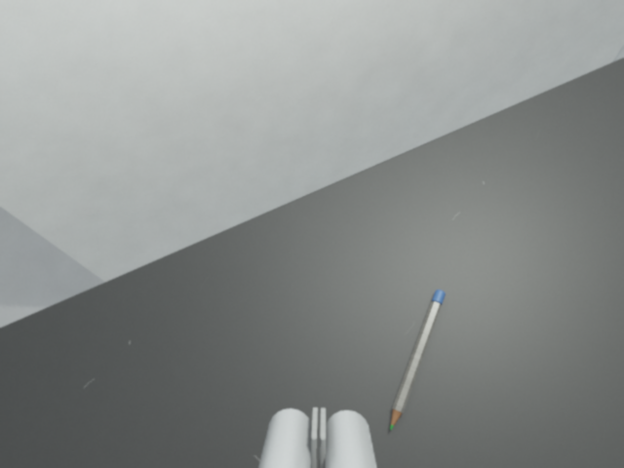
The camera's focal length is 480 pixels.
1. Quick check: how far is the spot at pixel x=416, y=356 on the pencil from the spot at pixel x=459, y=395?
3.8 centimeters.
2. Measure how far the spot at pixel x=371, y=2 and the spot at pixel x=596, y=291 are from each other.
55.6 centimeters.
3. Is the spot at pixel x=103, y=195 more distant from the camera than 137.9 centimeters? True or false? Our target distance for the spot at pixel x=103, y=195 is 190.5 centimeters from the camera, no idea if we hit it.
False.
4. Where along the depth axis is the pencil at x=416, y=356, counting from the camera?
33 centimeters.
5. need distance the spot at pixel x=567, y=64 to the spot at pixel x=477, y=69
30.3 centimeters.
